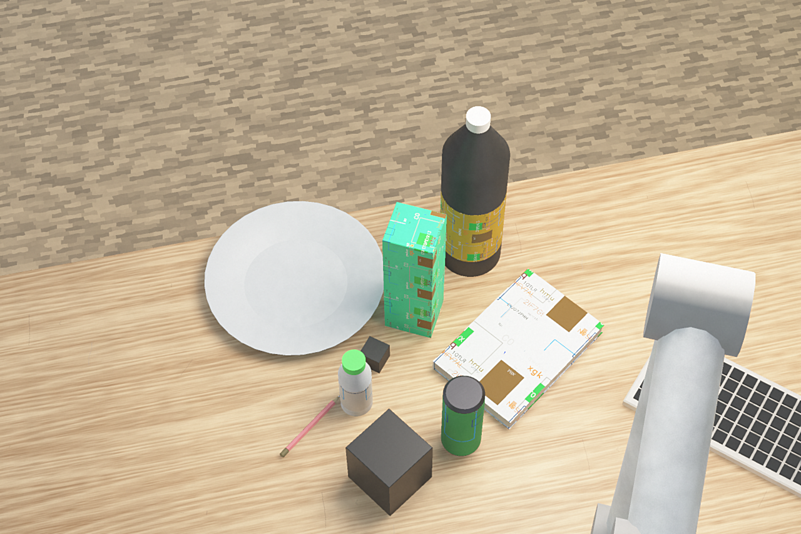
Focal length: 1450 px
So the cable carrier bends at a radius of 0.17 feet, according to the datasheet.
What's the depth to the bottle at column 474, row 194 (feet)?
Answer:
6.1 feet
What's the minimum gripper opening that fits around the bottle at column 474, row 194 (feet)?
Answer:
0.3 feet
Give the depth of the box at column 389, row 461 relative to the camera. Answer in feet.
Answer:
5.9 feet
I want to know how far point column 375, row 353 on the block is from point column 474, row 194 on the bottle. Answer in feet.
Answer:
0.8 feet
